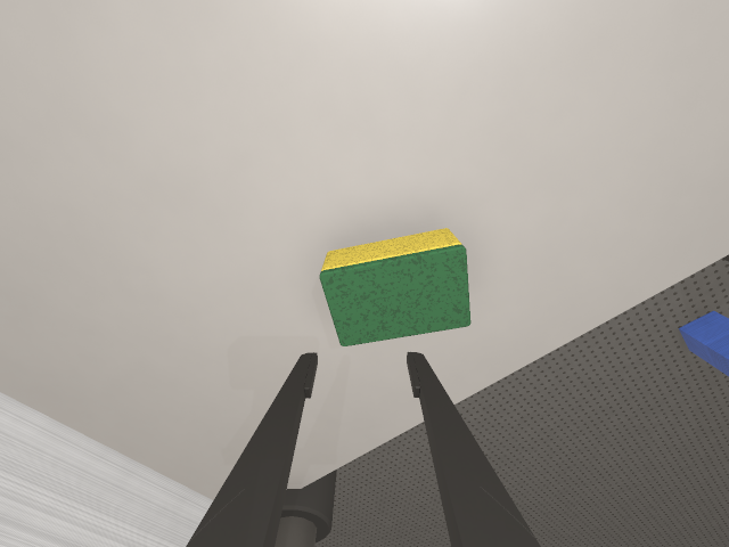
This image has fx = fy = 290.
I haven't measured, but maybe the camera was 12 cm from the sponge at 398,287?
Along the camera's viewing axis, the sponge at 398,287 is 18 cm out.
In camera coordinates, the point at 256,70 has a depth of 16.4 cm.
